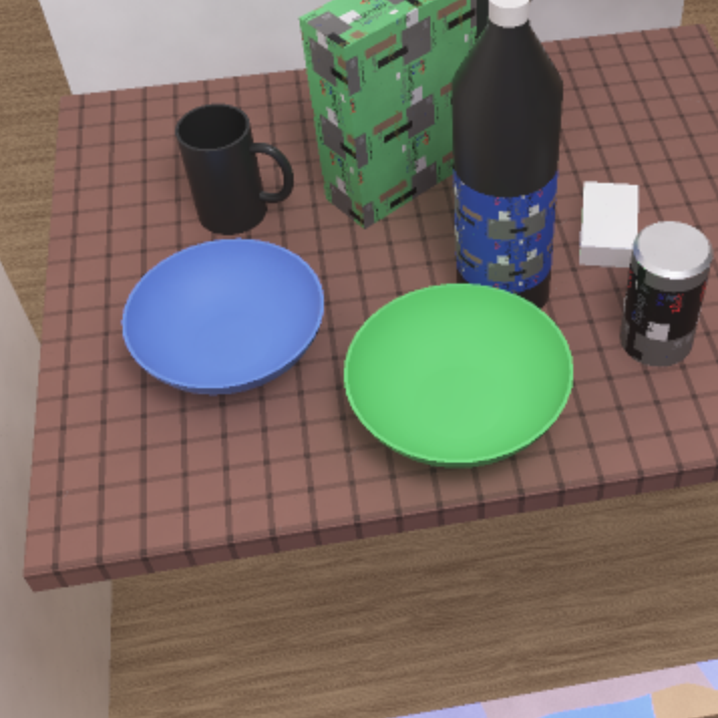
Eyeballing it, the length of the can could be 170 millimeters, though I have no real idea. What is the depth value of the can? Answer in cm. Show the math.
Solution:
Physical span ≈ 13.1 cm
Edges: (646, 365), (679, 221)
Apparent span = √((679 - 646)² + (365 - 221)²) = 148 px
Focal length ≈ 1120 px
Depth = focal length × physical span / apparent span = 1120 × 13.1 / 148 = 99.1 cm
